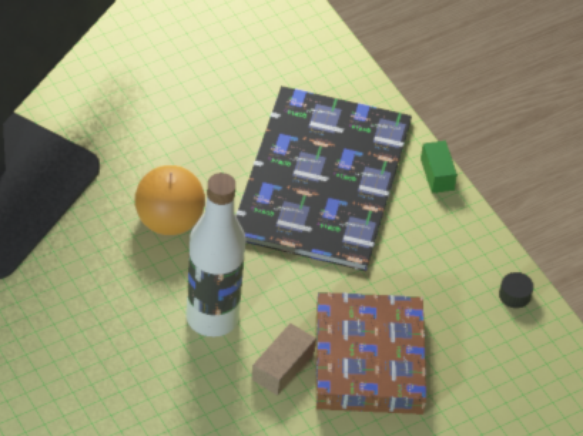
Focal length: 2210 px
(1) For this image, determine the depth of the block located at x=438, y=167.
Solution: around 258 cm
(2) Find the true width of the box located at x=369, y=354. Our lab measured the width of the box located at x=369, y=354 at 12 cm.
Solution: 12 cm
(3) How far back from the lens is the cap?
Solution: around 255 cm
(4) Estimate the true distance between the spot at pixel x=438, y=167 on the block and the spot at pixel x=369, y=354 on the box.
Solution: around 29 cm
